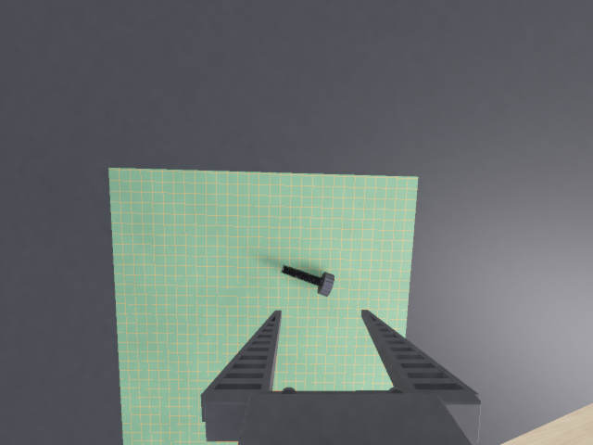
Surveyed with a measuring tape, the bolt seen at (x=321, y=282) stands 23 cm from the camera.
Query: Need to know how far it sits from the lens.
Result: The answer is 23 cm.
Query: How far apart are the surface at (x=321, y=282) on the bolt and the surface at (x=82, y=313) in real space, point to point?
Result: I get 22 cm.
